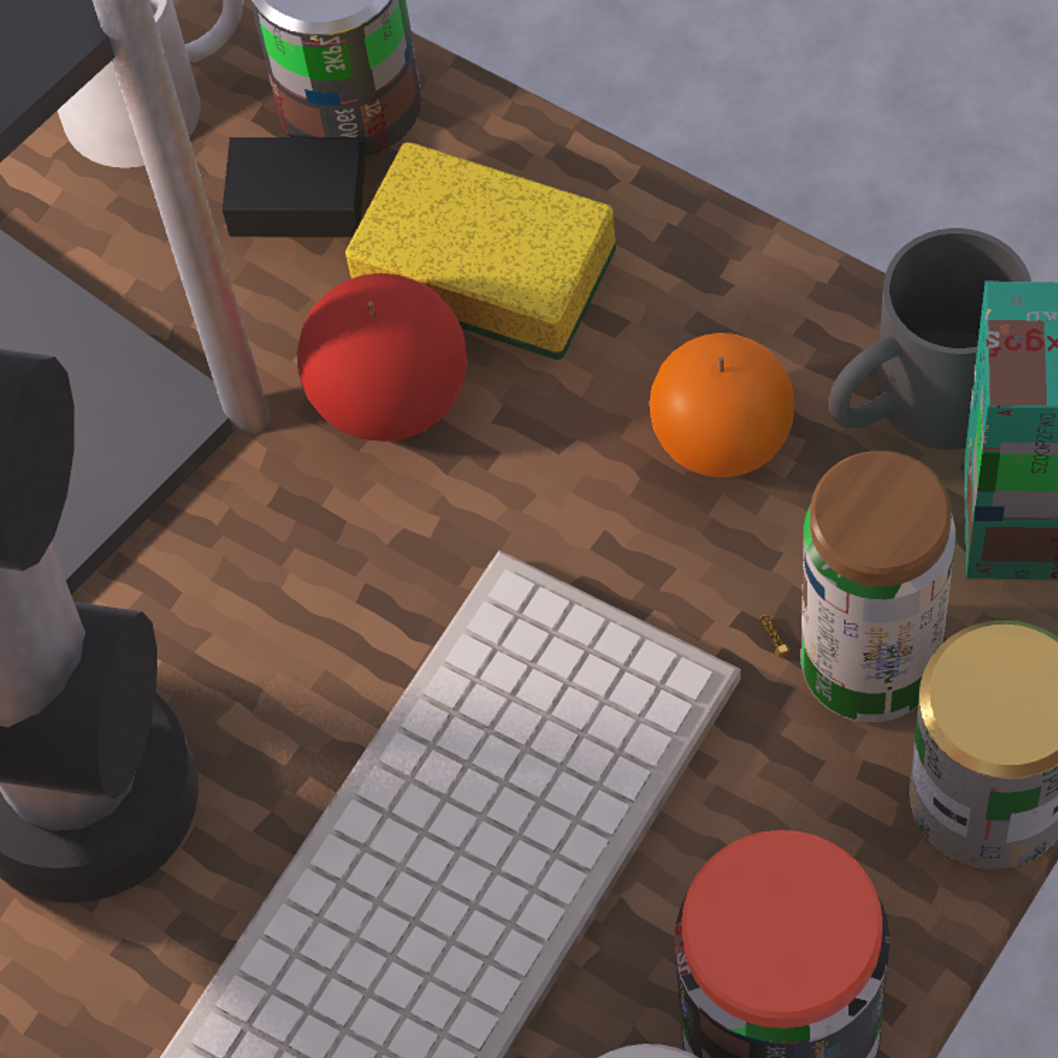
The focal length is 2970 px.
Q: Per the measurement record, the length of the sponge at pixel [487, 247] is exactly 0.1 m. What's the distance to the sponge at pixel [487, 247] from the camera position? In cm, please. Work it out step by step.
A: Physical size = 10.0 cm (from the question)
Opposite edges: (368, 211), (596, 287)
Size in the image = √((596 − 368)² + (287 − 211)²) = 240 px
Distance = focal length × physical size / size in the image = 2970 × 10.0 / 240 = 123.8 cm
